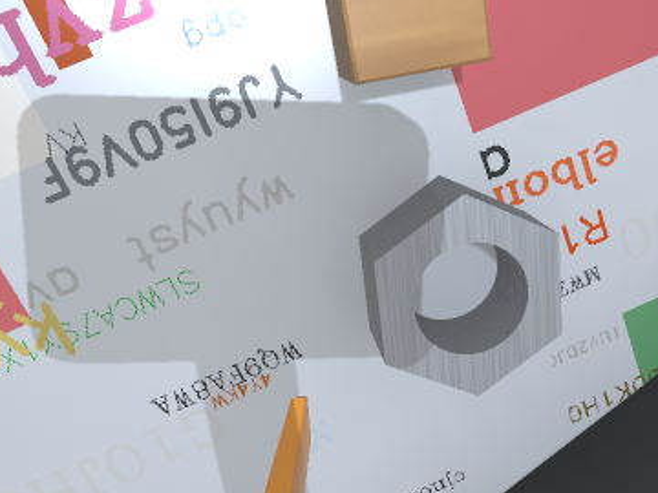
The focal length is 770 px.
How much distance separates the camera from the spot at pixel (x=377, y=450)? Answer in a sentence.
That's 18.6 centimetres.
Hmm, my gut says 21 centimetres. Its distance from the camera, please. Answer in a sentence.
Its depth is about 18.6 centimetres.
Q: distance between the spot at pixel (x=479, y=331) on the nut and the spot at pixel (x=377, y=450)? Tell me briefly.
About 4.2 centimetres apart.
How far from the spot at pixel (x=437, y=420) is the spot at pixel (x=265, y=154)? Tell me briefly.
About 7.7 centimetres apart.
